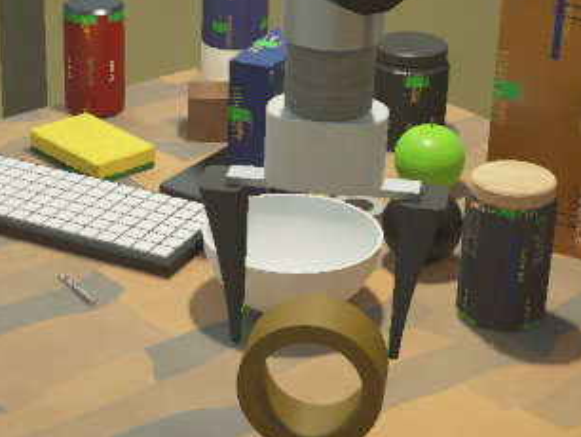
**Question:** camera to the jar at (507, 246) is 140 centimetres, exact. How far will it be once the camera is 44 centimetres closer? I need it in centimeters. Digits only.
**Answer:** 96

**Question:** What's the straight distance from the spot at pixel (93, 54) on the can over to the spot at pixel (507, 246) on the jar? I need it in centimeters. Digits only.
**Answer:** 60.9

